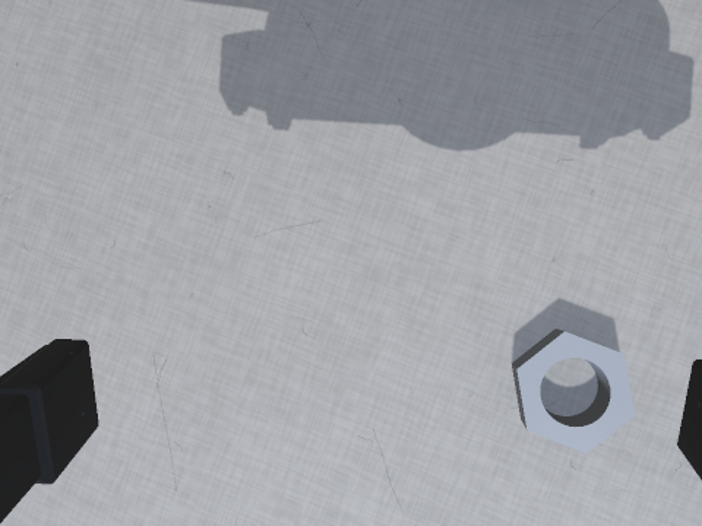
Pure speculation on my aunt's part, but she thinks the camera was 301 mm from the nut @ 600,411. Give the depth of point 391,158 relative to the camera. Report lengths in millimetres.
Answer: ~268 mm
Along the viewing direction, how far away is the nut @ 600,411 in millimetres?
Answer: ~237 mm
